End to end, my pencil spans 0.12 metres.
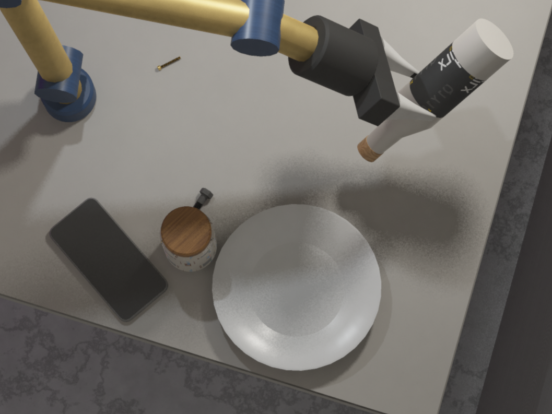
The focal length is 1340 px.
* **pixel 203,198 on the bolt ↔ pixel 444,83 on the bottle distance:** 0.36 metres.
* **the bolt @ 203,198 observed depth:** 1.72 metres.
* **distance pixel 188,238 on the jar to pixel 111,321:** 0.16 metres.
